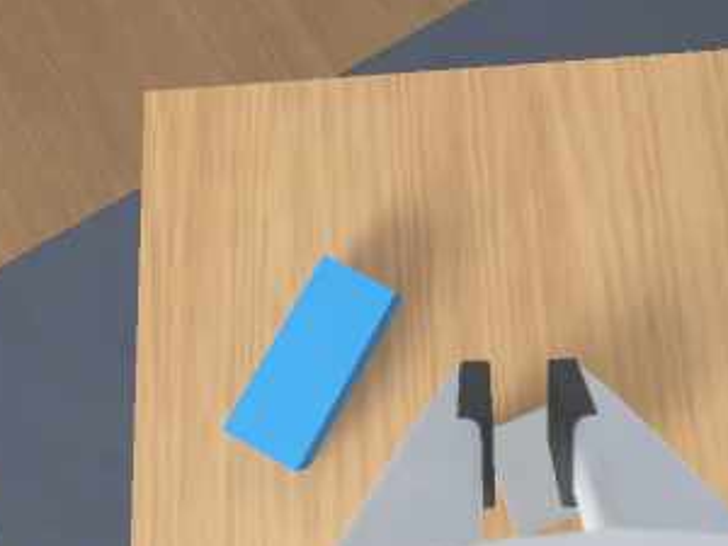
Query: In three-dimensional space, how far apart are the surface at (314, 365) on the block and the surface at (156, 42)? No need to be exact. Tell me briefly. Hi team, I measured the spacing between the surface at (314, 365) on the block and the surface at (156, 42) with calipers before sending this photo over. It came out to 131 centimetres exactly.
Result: I'll go with the given 131 centimetres.
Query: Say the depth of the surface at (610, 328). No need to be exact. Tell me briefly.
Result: The depth is 31 centimetres.
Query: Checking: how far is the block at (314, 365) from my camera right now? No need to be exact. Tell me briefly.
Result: It's 30 centimetres away.
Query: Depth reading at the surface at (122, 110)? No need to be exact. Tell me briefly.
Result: That's 144 centimetres.
